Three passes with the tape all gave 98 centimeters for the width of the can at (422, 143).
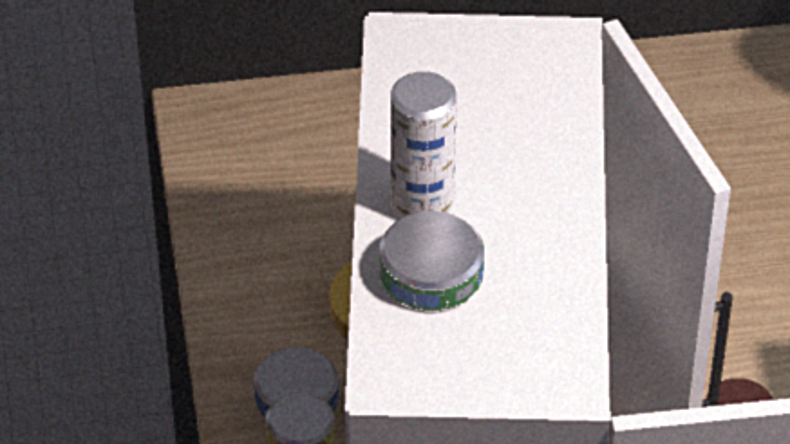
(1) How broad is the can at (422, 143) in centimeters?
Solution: That 98 centimeters doesn't fit this picture. I'd estimate 5 centimeters.
